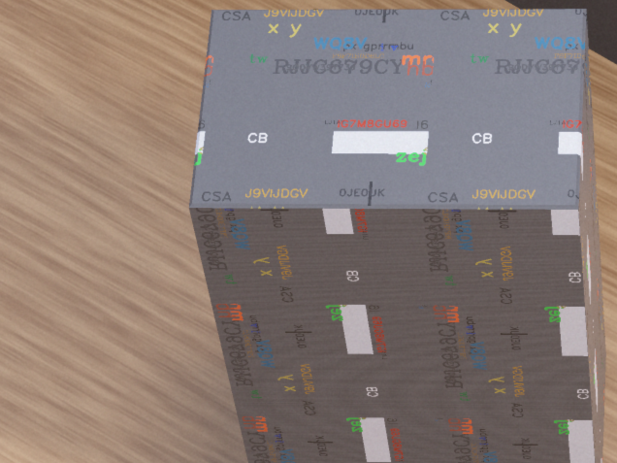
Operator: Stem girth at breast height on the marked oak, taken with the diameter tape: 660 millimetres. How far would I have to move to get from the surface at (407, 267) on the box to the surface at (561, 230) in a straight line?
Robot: Approximately 43 millimetres.
